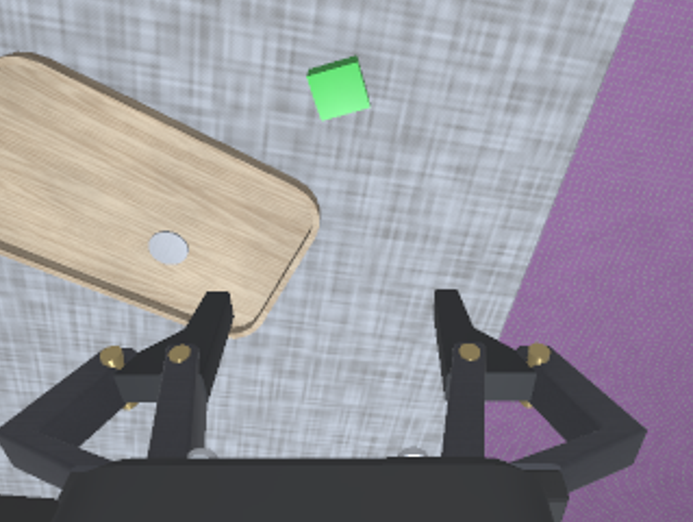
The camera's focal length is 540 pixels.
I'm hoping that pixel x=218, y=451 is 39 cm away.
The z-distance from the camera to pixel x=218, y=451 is 47 cm.
